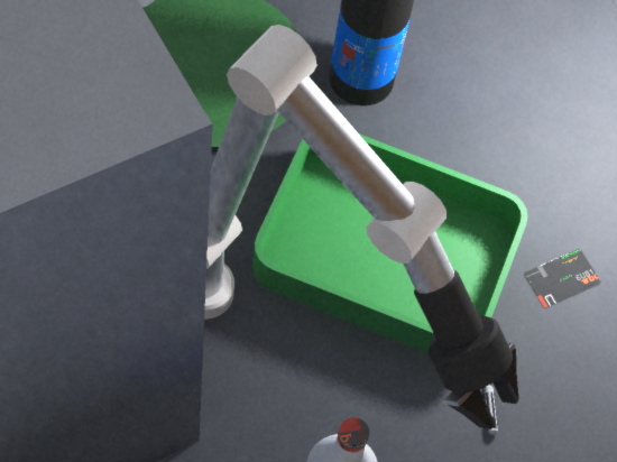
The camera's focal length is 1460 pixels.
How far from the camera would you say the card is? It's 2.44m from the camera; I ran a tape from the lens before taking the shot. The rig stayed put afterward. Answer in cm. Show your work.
Depth = 244.0 cm, as given
So the depth is 244.0 cm.
